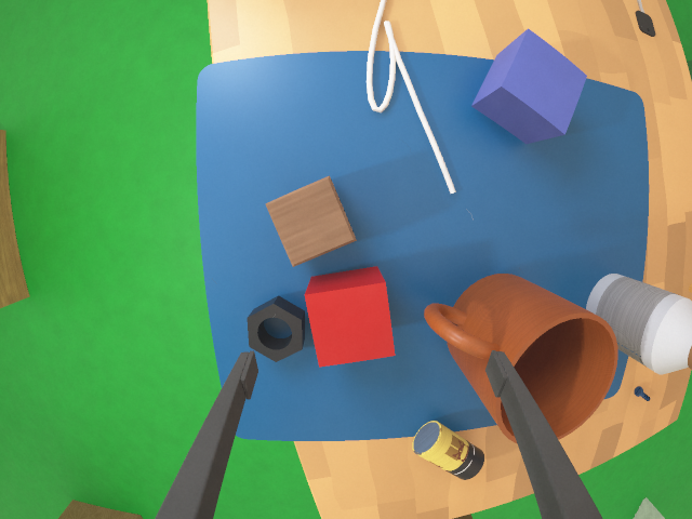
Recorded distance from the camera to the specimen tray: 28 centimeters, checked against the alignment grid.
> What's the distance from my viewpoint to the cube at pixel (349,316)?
20.3 centimeters
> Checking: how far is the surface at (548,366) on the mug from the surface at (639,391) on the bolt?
18.8 centimeters
